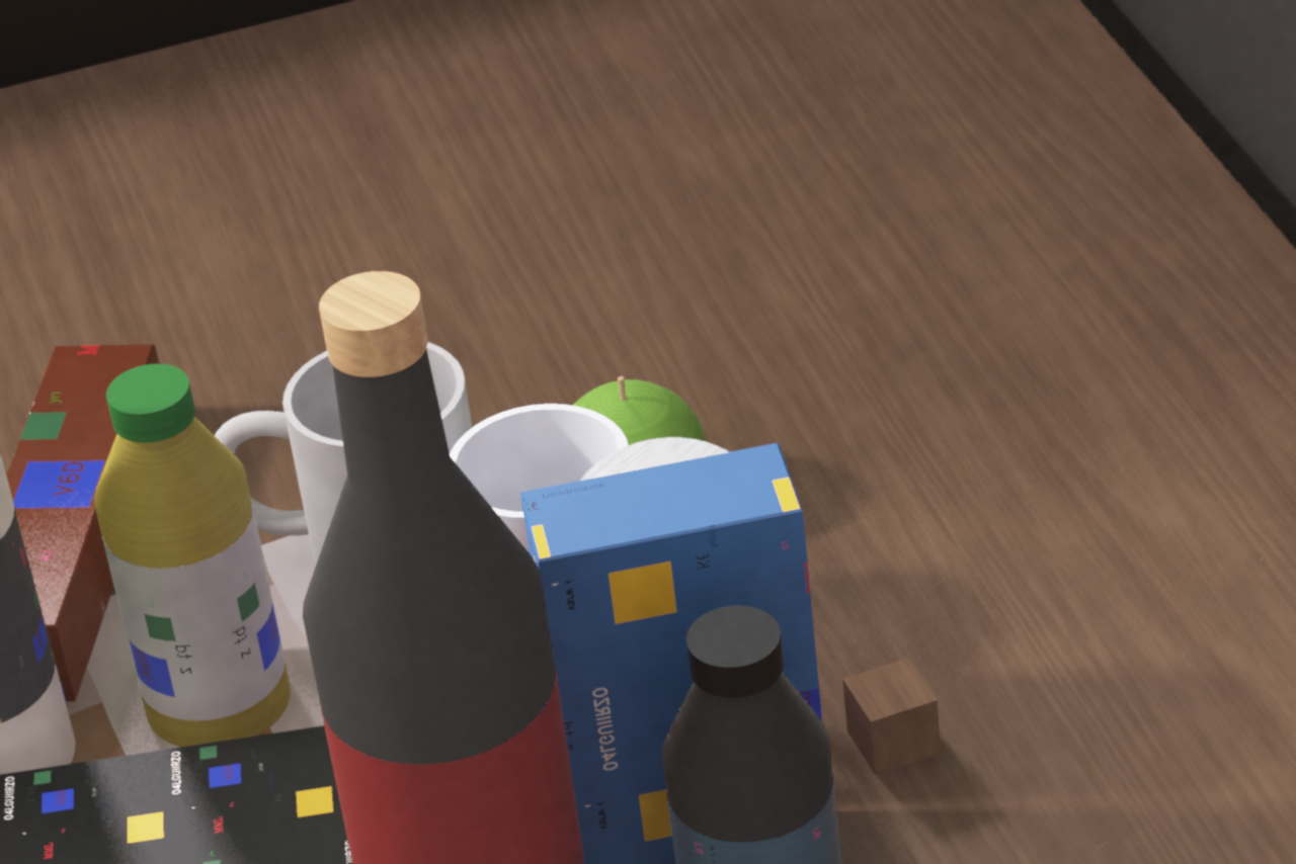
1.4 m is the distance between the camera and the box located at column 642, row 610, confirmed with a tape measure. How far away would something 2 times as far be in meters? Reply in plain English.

That comes to 2.8 m.

